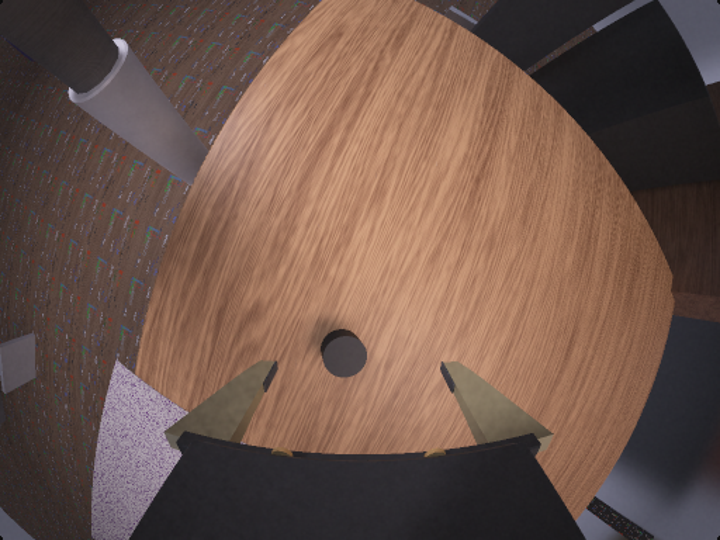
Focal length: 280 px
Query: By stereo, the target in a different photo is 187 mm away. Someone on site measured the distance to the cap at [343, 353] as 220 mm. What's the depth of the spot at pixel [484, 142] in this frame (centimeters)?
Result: 26.8 cm
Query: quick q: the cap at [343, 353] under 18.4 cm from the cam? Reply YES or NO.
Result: NO
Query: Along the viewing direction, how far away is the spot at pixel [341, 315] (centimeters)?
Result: 24.2 cm
